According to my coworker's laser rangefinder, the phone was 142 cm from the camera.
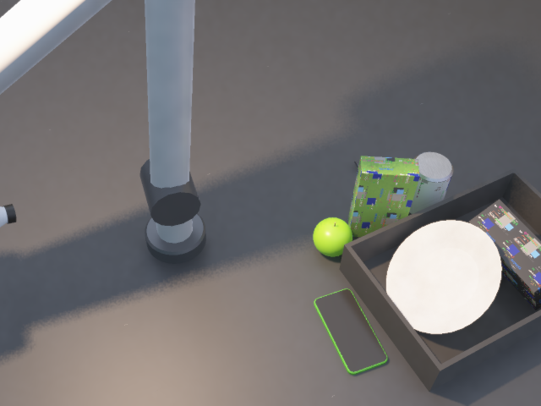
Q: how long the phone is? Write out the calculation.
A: Distance from the camera ≈ 142.0 cm (as stated)
Edges: (332, 293), (369, 369)
Size in the image = √((369 - 332)² + (369 - 293)²) = 85 px
Focal length ≈ 670 px
True size = distance from the camera · size in the image / focal length = 142.0 · 85 / 670 = 18.0 cm
